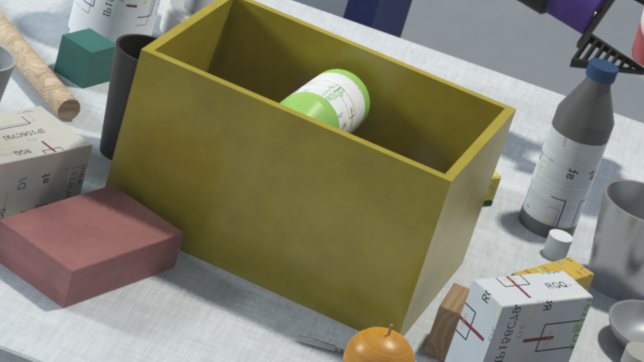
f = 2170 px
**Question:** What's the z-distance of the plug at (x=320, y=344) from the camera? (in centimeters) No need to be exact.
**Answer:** 187 centimetres

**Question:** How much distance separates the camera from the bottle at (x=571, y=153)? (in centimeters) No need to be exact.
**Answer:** 214 centimetres

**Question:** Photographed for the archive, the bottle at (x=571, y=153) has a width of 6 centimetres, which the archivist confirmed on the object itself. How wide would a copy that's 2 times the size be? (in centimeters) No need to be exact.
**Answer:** 12 centimetres

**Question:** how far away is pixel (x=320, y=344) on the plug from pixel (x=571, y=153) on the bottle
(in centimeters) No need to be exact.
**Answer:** 41 centimetres

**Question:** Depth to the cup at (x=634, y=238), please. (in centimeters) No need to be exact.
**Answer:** 212 centimetres

